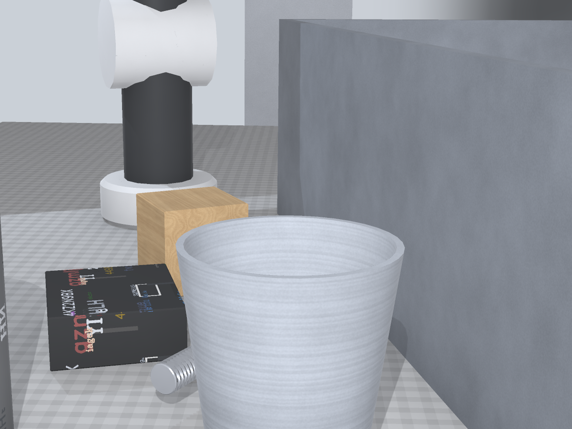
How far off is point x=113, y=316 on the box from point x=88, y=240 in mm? Approximately 256 mm.
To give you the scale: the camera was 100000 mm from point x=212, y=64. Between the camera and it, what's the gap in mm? I think there's been a mix-up: it looks like 762 mm, not 100000 mm.
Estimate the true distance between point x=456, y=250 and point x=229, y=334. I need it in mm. Approximately 144 mm.
